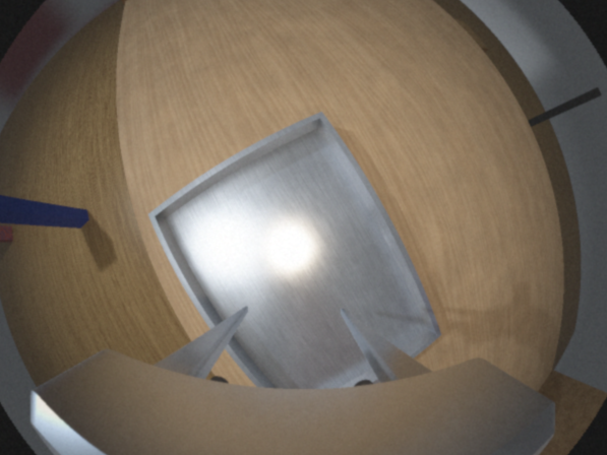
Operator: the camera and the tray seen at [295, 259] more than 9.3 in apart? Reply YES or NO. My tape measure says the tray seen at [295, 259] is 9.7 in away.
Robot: YES
